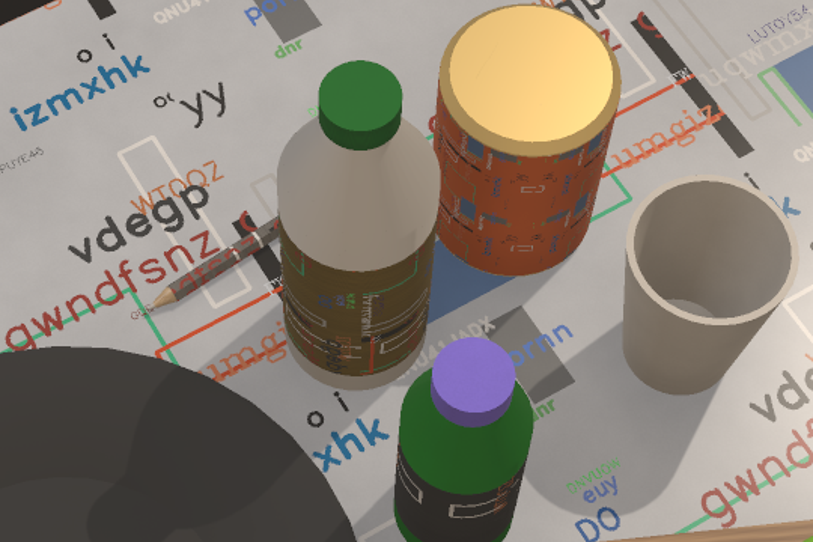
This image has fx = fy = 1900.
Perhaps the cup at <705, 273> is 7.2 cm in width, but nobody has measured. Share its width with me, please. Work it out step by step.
Distance: about 75.5 cm
Edge pixels: (628, 229), (757, 330)
Apparent size = sqrt((757 - 628)^2 + (330 - 229)^2) = 164 px
Actual size = distance * apparent size / focal length = 75.5 * 164 / 1900 = 6.5 cm
